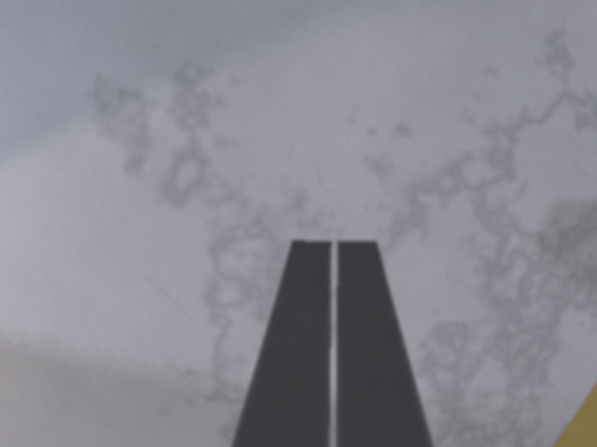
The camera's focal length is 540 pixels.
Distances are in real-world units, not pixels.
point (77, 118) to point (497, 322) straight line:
16 cm.
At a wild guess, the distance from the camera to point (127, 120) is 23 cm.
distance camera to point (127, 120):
16 cm.
